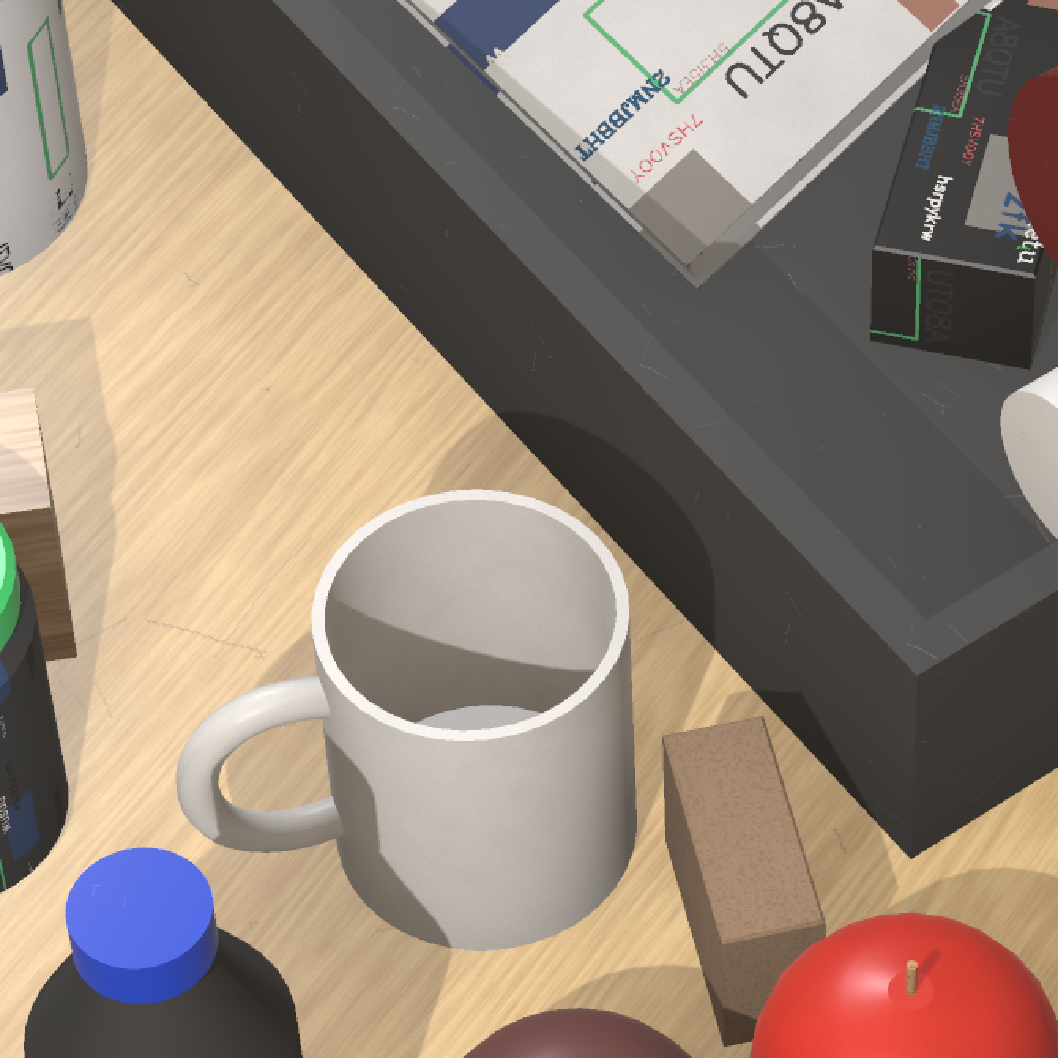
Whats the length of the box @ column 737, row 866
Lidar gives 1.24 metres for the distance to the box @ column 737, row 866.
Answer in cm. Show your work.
Depth = 124.0 cm (from the question)
Opposite edges: (702, 729), (775, 986)
Apparent span = √((775 - 702)² + (986 - 729)²) = 267 px
Focal length ≈ 5260 px
True span = depth · apparent span / focal length = 124.0 · 267 / 5260 = 6.3 cm
